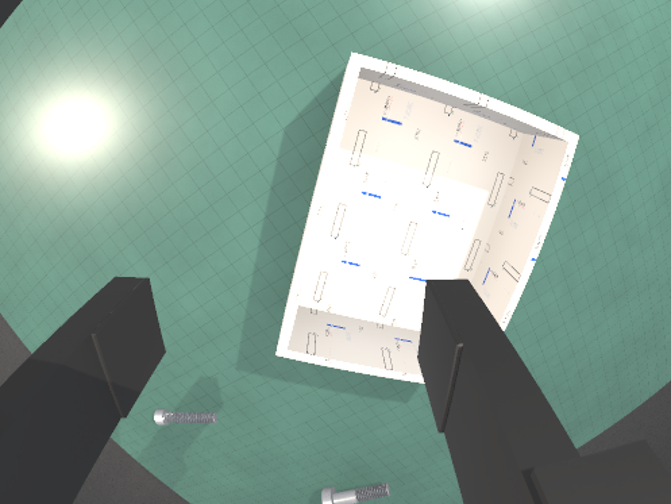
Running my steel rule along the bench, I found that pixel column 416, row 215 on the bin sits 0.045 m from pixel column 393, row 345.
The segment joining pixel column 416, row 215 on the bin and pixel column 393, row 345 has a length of 0.045 m.
